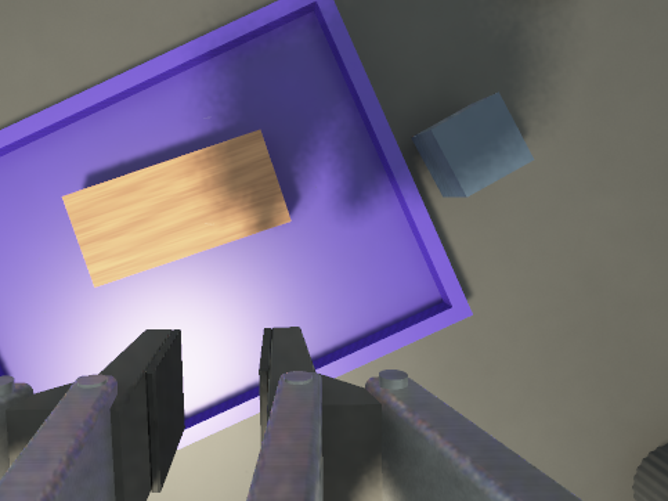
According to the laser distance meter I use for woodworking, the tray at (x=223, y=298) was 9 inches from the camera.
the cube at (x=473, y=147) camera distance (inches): 8
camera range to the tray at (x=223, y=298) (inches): 9
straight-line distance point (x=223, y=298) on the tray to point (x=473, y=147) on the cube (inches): 5
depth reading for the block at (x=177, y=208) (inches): 8
